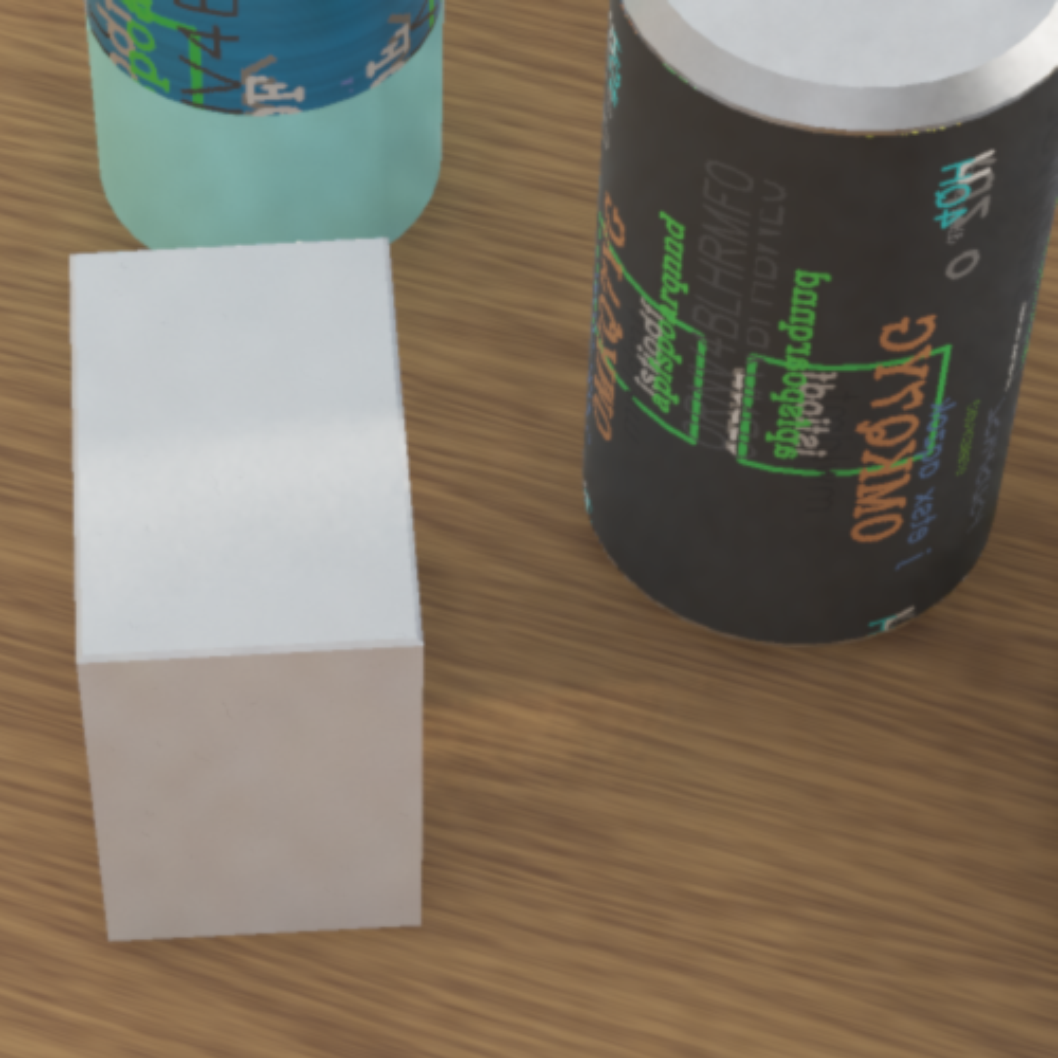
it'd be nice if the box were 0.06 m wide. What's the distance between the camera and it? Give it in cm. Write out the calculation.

Real span ≈ 4.6 cm
Endpoints: (77, 598), (415, 580)
Span in pixels = √((415 - 77)² + (598 - 580)²) = 338 px
Focal length ≈ 3810 px
Distance from the camera = focal length × real span / span in pixels = 3810 × 4.6 / 338 = 51.9 cm
